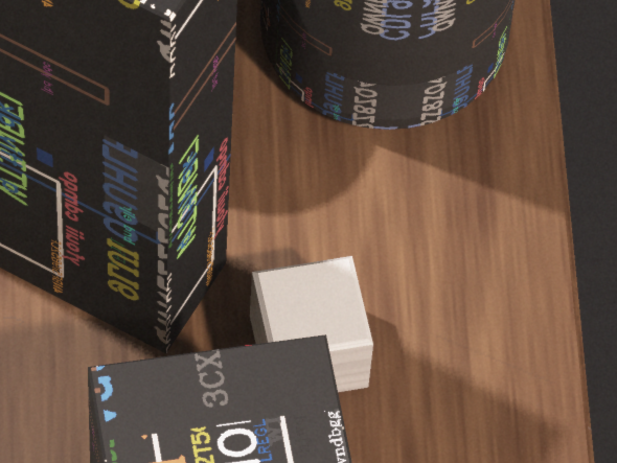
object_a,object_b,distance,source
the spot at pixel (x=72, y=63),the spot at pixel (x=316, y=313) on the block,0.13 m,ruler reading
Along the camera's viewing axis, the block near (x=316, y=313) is 1.104 m out.
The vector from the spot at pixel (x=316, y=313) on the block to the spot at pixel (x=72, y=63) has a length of 0.13 m.
